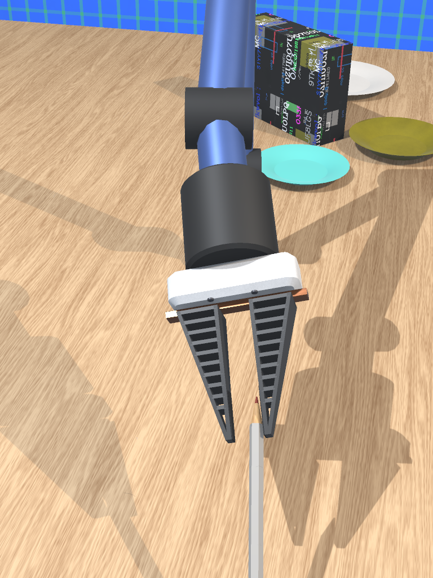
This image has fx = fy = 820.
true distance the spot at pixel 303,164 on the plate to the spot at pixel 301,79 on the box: 142 millimeters
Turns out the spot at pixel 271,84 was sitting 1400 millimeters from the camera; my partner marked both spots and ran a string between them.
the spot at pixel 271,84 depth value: 1400 millimeters
